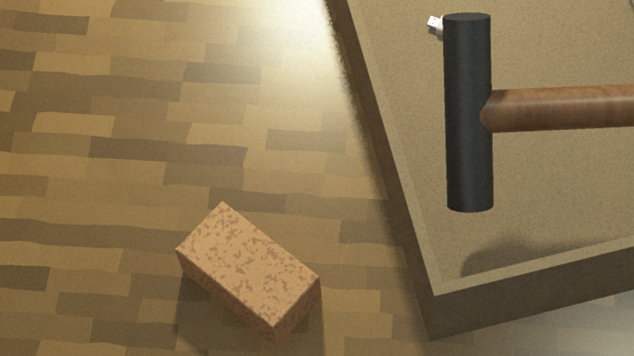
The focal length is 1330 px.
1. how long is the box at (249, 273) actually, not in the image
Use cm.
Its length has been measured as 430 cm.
430 cm can't be right. It looks like about 7.9 cm.
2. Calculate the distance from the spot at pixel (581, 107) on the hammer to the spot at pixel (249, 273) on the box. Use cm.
20.7 cm
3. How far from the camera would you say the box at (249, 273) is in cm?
74.2 cm
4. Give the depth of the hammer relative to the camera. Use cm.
74 cm
